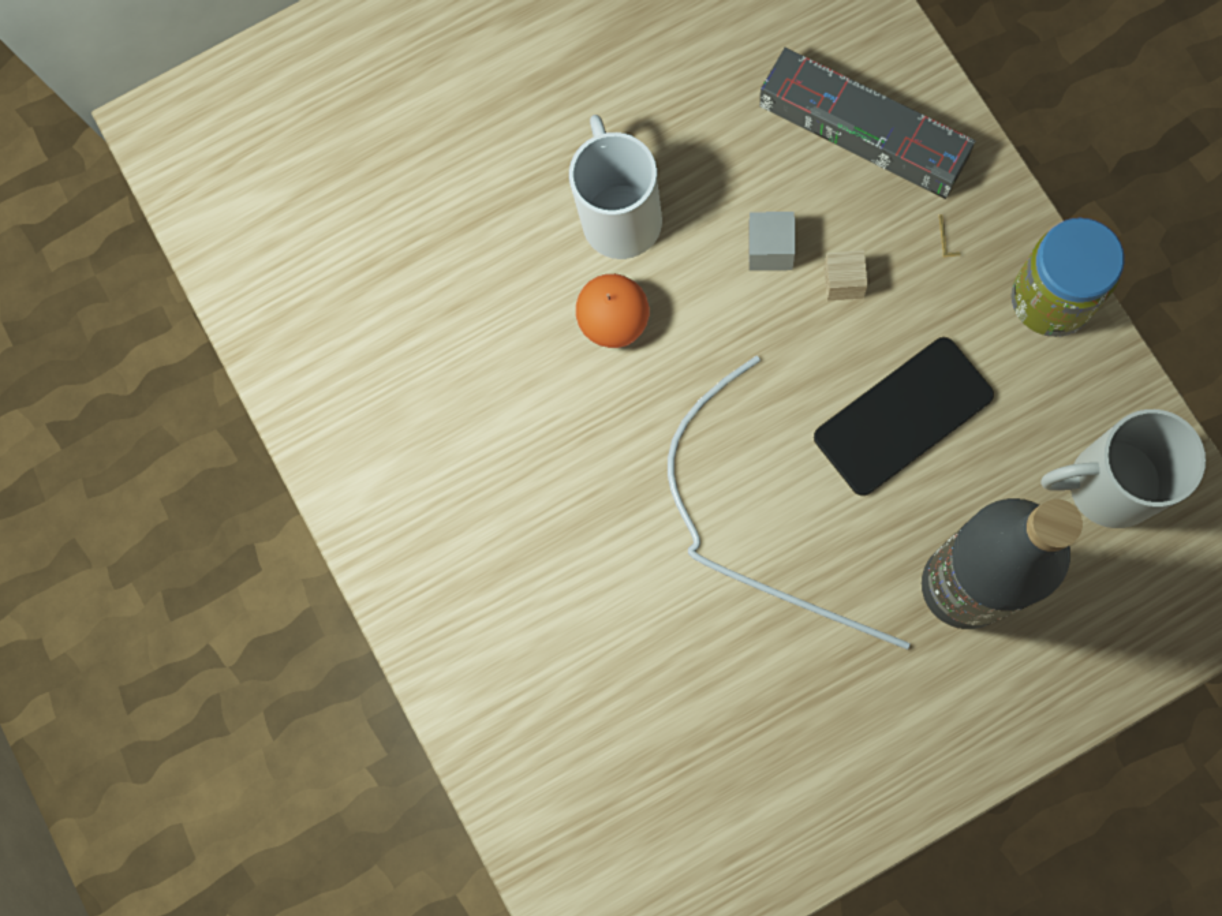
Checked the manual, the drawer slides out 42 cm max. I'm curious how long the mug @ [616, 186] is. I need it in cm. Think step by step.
Distance ≈ 108.6 cm
Endpoints: (607, 132), (623, 258)
Size in pixels = sqrt((623 - 607)^2 + (258 - 132)^2) = 127 px
Focal length ≈ 1270 px
True size = distance * size in pixels / focal length = 108.6 * 127 / 1270 = 10.9 cm
